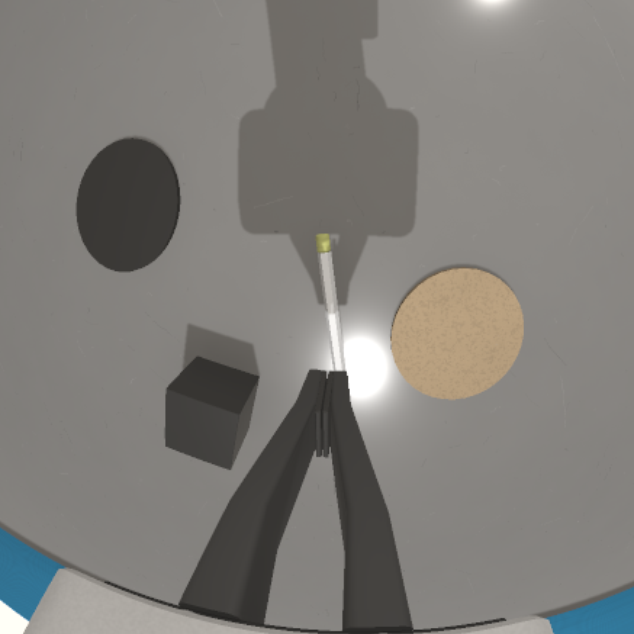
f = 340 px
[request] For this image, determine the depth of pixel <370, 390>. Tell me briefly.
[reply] The range from the camera to pixel <370, 390> is 230 mm.
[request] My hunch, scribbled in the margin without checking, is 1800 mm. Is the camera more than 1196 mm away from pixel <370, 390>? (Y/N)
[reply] N
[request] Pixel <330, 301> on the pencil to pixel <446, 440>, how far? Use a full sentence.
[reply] Measured in 3D, the distance from pixel <330, 301> on the pencil to pixel <446, 440> is 141 mm.
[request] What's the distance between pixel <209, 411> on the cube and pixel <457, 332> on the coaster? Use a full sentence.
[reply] From pixel <209, 411> on the cube to pixel <457, 332> on the coaster it is 161 mm.
